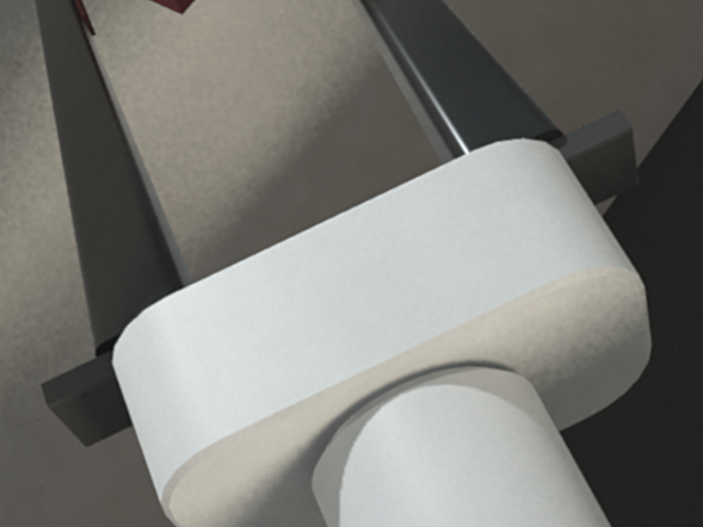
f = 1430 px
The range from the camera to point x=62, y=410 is 26.7 cm.
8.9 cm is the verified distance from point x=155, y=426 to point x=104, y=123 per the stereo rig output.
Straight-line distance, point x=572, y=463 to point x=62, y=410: 10.2 cm.
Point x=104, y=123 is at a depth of 32.1 cm.
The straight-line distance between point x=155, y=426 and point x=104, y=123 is 8.9 cm.
